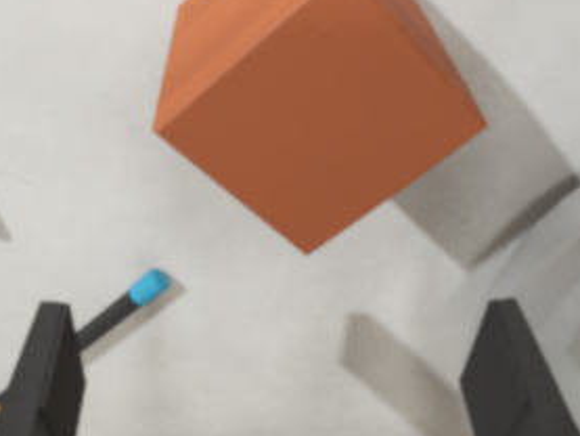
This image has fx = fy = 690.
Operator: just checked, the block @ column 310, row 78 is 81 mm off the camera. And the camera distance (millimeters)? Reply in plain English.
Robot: It's 81 mm, as stated.
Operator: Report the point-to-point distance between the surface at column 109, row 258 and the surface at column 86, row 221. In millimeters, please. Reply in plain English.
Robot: It comes to 12 mm.
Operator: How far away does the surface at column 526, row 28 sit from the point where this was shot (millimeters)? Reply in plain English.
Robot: The camera is 125 mm from the surface at column 526, row 28.
